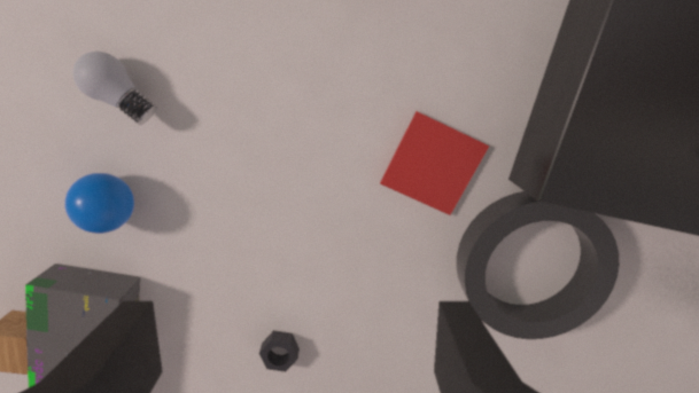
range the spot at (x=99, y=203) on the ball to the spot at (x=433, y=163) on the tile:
213 mm
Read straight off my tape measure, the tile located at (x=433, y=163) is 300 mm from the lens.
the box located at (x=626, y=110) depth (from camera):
246 mm
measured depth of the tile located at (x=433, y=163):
300 mm
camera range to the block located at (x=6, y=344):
308 mm
